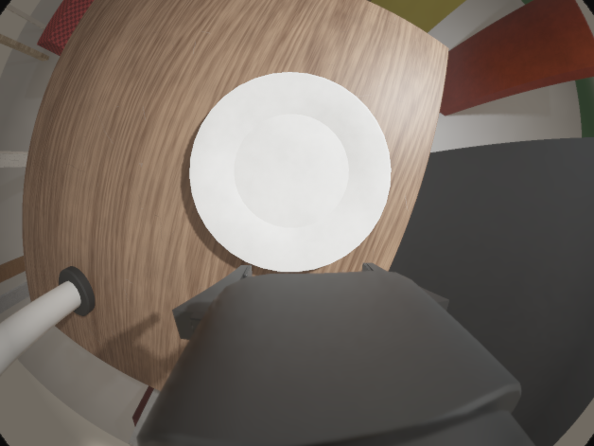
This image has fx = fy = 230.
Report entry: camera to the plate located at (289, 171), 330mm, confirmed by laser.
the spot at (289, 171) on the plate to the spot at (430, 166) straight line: 966mm
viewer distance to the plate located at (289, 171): 330mm
